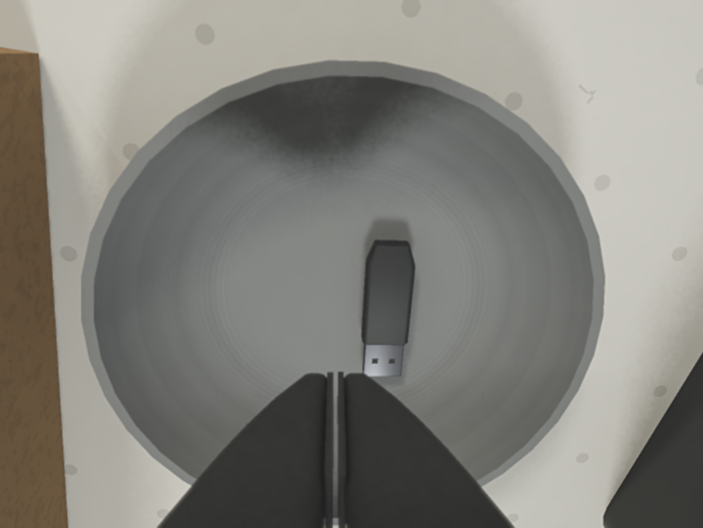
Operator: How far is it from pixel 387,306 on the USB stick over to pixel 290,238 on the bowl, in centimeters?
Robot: 3.4
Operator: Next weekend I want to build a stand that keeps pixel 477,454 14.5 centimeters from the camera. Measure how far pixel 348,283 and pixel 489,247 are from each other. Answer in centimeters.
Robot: 4.3
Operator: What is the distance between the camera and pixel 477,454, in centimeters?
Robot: 15.5
